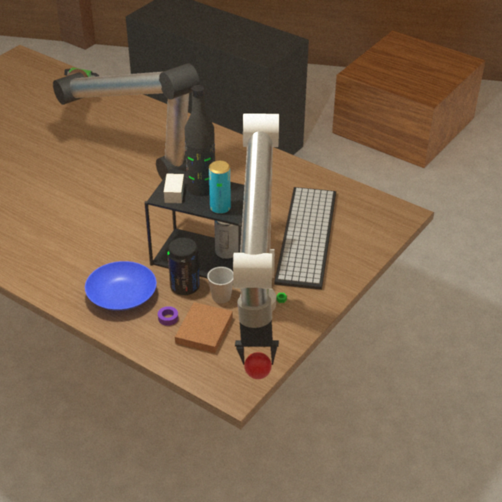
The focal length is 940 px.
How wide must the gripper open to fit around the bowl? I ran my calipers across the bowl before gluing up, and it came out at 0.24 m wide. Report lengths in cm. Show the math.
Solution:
Actual size ≈ 24.0 cm, as given
No estimate is needed, so the answer is 24.0 cm.
